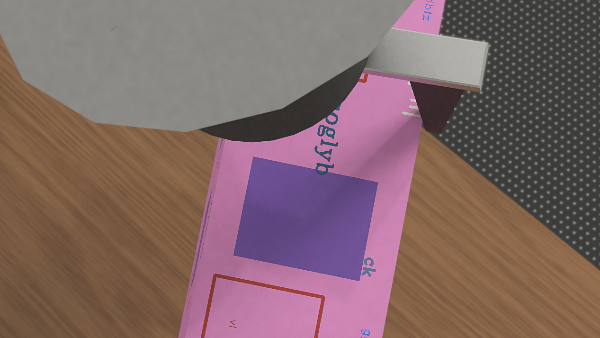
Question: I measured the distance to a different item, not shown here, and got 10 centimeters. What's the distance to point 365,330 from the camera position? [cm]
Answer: 71.1 cm

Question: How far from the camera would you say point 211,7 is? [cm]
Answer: 46.6 cm

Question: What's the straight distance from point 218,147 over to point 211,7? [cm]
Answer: 37.8 cm

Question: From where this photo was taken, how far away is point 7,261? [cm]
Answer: 102.2 cm

